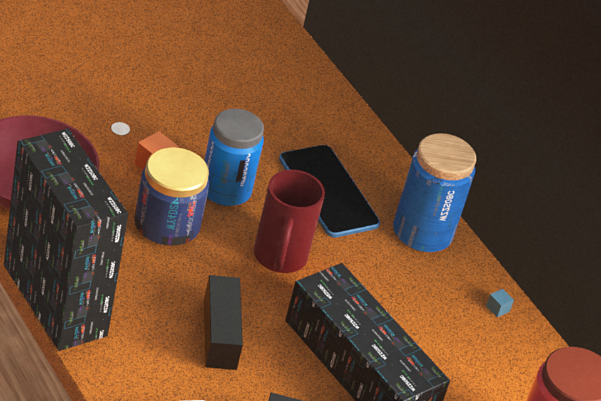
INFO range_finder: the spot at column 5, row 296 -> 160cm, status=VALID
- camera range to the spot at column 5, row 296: 160cm
